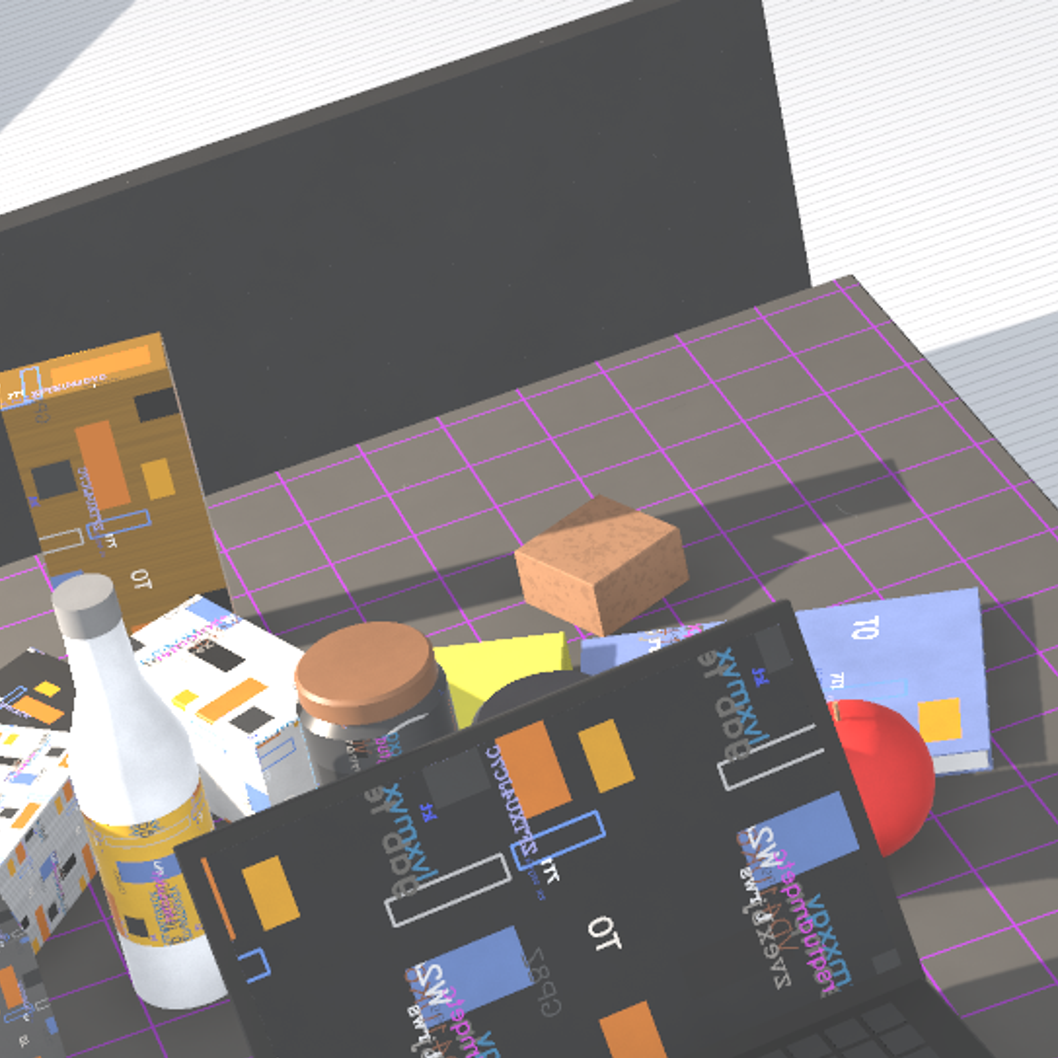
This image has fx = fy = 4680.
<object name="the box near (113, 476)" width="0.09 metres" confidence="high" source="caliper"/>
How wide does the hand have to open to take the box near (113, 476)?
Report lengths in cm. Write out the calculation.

Real span ~ 9.0 cm, as given
There's nothing to calculate: the width is 9.0 cm.
